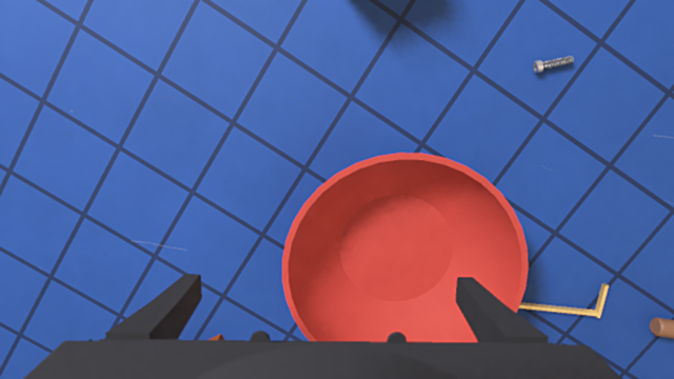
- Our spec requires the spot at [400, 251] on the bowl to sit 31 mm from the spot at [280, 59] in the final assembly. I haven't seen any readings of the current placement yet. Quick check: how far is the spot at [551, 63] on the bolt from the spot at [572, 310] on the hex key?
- 141 mm
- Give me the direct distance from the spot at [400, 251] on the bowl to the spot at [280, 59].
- 123 mm
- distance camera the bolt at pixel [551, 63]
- 216 mm
